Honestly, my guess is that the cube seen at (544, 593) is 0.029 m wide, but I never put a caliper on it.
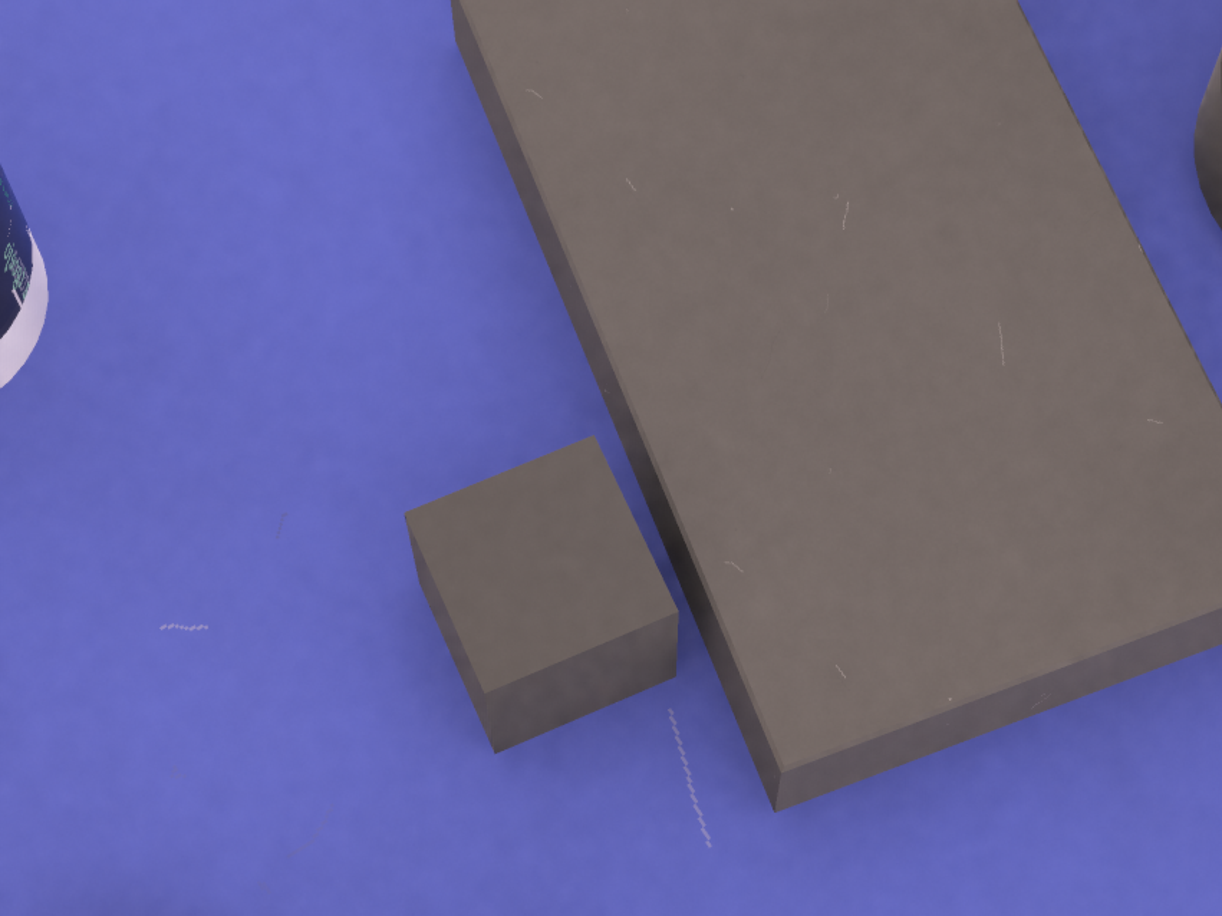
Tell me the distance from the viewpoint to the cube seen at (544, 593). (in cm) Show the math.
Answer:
True span: about 4.0 cm
Opposite edges: (443, 636), (648, 548)
Apparent span = sqrt((648 - 443)^2 + (636 - 548)^2) = 223 px
Focal length: about 2740 px
Distance from the camera = focal length * true span / apparent span = 2740 * 4.0 / 223 = 49.1 cm
